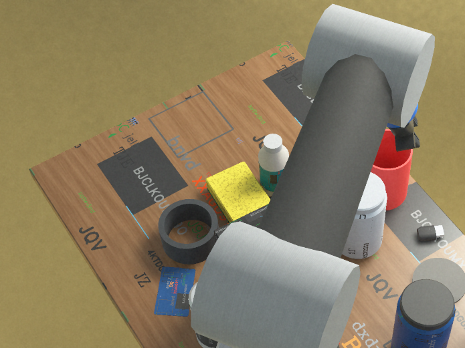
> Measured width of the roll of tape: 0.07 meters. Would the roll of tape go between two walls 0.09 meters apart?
yes
